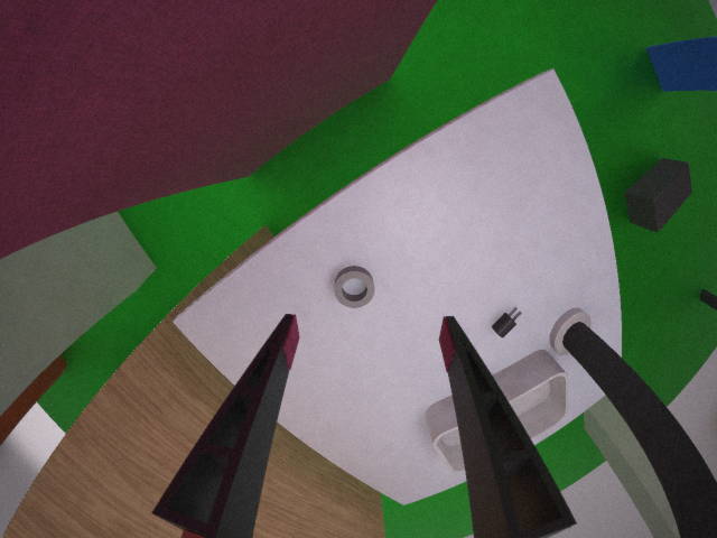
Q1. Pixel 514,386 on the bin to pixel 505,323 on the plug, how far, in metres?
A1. approx. 0.12 m

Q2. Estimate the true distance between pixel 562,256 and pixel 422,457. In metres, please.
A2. approx. 0.493 m

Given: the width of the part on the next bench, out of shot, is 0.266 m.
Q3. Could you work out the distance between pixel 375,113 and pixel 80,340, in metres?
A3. approx. 2.386 m

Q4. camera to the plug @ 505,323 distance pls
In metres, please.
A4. approx. 0.396 m

